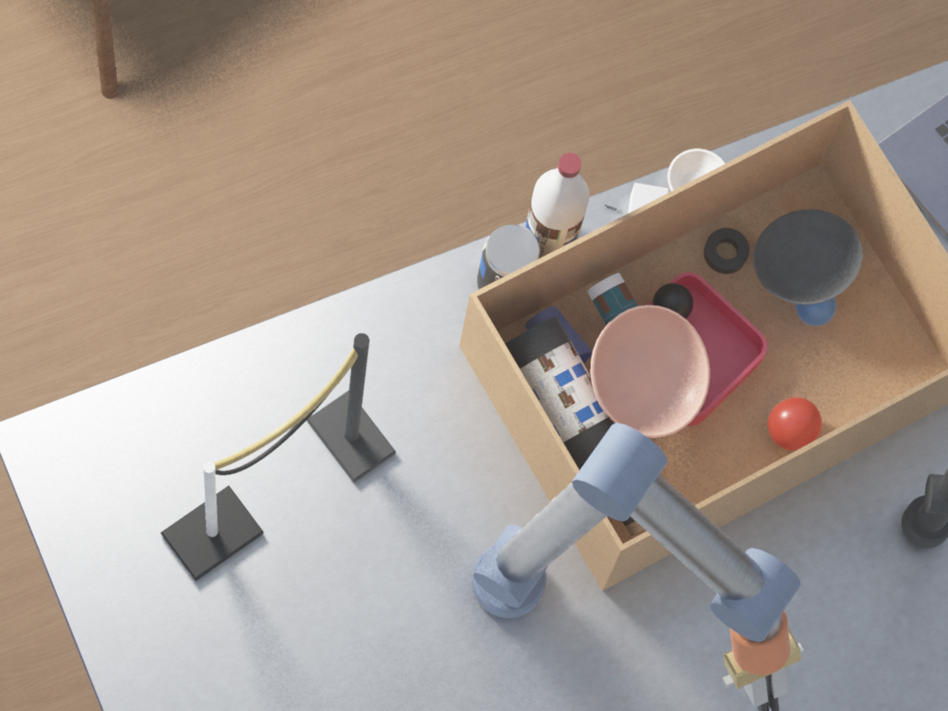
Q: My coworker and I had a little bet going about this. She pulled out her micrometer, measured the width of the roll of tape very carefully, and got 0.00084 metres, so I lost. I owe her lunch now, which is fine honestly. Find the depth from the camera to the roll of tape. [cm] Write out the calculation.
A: 0.00084 metres can't be right, so I'll go by the picture.
Real span ≈ 6.3 cm
Opposite edges: (706, 241), (746, 260)
Span in pixels = √((746 - 706)² + (260 - 241)²) = 44 px
Focal length ≈ 3040 px
Depth = focal length × real span / span in pixels = 3040 × 6.3 / 44 = 435.3 cm
